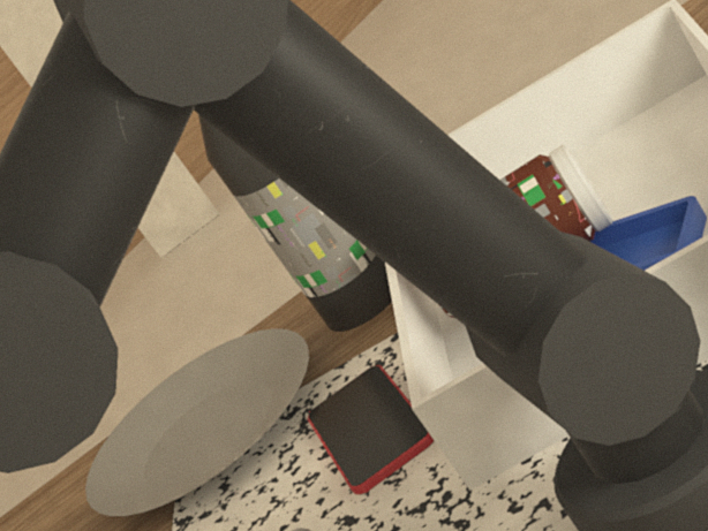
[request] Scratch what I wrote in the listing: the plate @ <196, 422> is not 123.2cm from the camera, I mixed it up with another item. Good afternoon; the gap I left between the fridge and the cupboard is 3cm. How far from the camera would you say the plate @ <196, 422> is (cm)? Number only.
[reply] 138.4
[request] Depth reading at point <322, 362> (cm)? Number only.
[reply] 135.4
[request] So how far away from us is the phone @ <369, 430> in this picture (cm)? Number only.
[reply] 119.5
